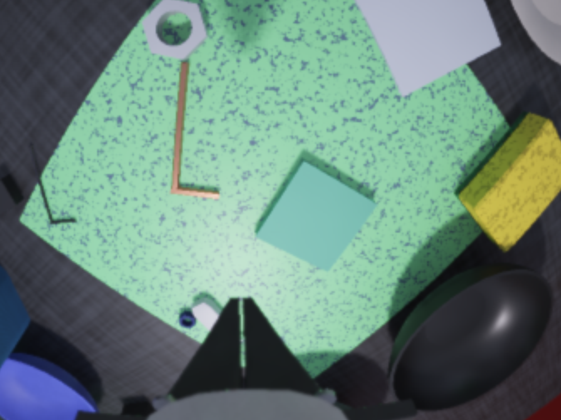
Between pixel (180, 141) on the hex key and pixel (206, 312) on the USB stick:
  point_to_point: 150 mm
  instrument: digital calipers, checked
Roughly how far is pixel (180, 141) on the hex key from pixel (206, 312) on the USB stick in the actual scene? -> 150 mm.
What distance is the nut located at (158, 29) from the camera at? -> Approx. 212 mm.
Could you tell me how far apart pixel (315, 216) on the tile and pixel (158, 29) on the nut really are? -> Approx. 177 mm.
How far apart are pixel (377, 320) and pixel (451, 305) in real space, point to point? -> Approx. 81 mm.
